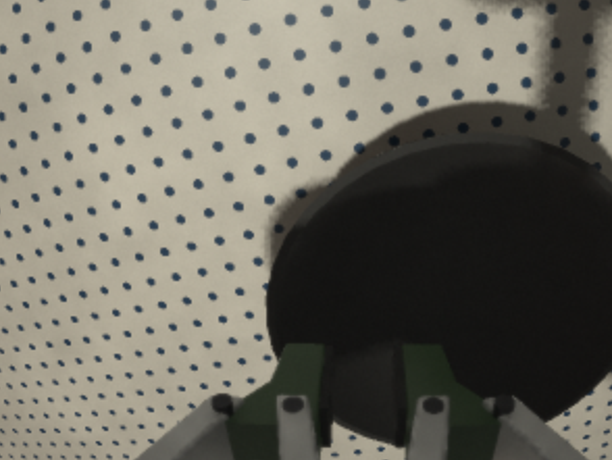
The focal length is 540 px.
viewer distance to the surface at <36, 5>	17.8 cm.
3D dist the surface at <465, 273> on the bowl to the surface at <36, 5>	20 cm.
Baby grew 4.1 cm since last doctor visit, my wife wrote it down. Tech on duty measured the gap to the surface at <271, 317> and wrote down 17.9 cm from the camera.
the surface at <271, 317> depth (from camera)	17.9 cm.
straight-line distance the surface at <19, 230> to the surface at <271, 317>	13.3 cm.
